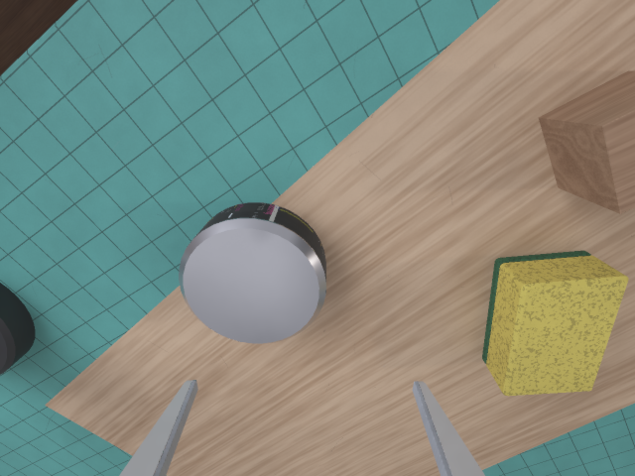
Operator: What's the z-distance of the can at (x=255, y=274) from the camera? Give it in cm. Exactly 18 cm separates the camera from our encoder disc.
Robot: 17.9
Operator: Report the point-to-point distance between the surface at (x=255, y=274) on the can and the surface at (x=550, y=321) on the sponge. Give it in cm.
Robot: 17.3
